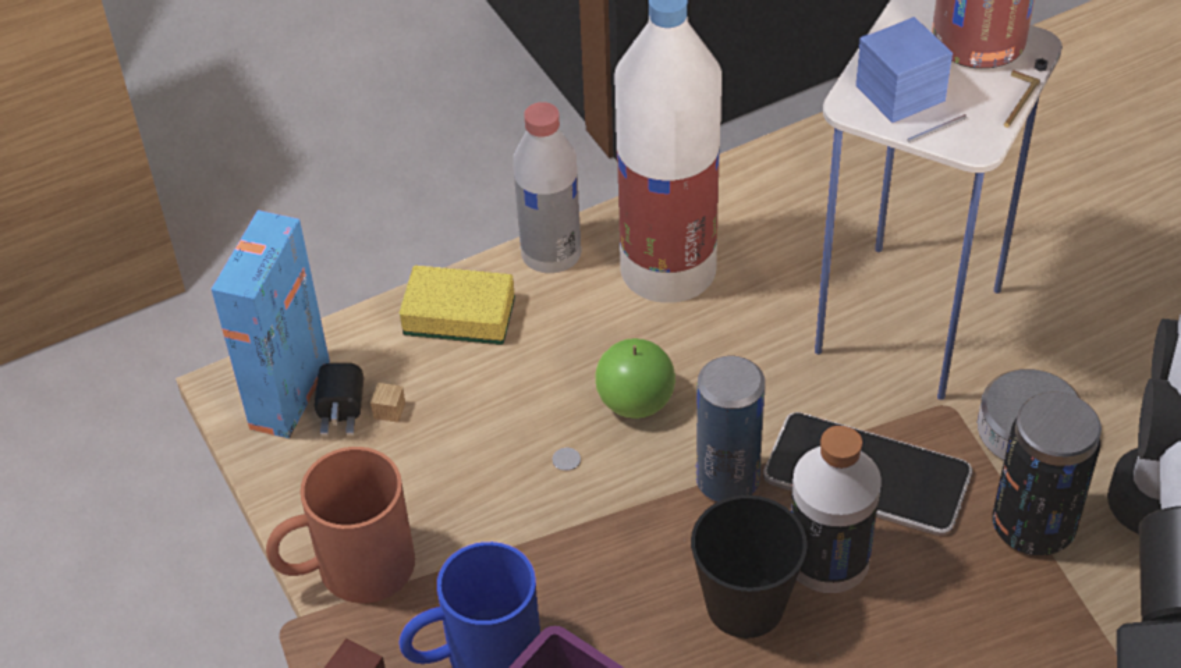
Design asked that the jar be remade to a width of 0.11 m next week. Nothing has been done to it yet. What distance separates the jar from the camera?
About 1.43 m.
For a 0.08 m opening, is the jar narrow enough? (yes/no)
Yes.
